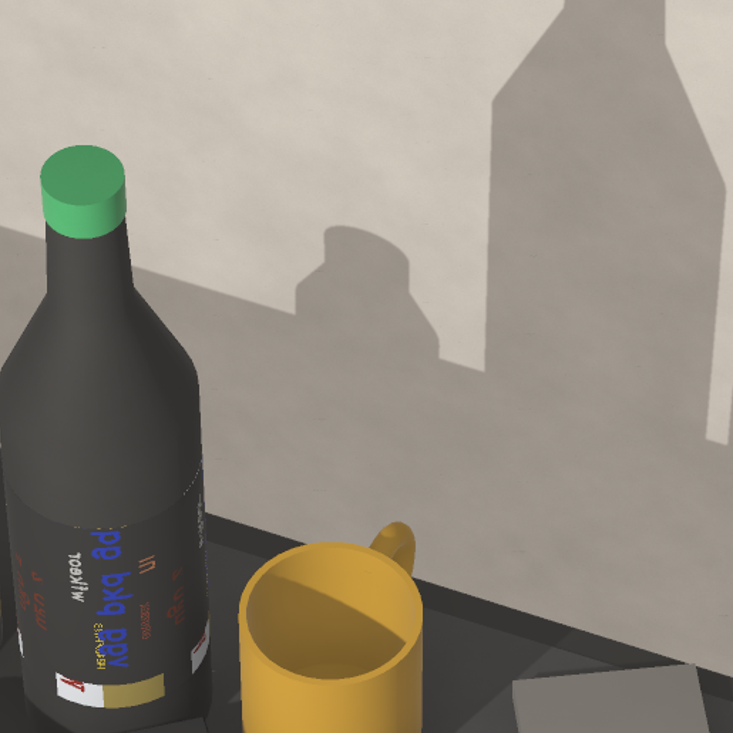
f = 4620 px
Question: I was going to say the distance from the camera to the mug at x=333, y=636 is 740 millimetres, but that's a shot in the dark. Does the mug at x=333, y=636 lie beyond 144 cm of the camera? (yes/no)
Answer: Yes

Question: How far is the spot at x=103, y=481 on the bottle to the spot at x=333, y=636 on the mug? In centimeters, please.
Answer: Around 18 cm

